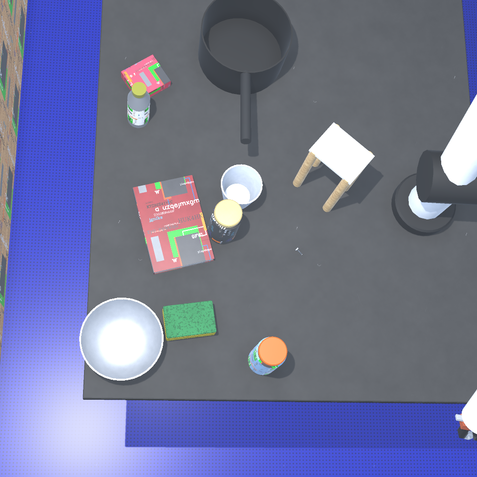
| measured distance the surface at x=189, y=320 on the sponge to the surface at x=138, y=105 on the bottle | 0.46m |
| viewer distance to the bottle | 1.77m |
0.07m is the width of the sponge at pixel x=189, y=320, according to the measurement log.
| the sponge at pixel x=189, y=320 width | 0.07m |
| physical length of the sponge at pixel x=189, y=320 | 0.1m |
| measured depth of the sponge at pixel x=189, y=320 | 1.76m |
